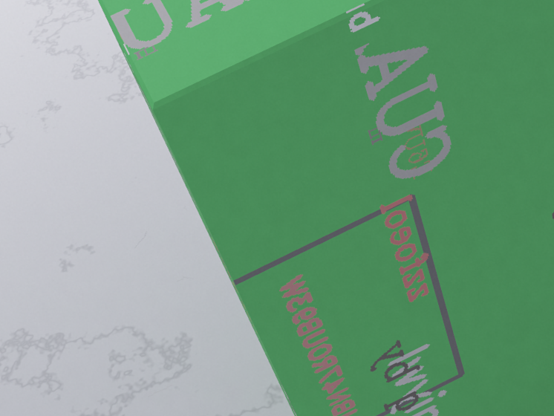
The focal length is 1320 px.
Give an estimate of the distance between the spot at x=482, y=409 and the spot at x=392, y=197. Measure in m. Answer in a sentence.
My estimate is 0.093 meters.
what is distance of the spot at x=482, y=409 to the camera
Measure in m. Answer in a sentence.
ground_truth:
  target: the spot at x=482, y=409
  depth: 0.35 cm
Roughly 0.352 meters. The 0.35 cm figure must have the wrong number or unit.
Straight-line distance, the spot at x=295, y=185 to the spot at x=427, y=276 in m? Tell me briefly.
About 0.052 meters apart.
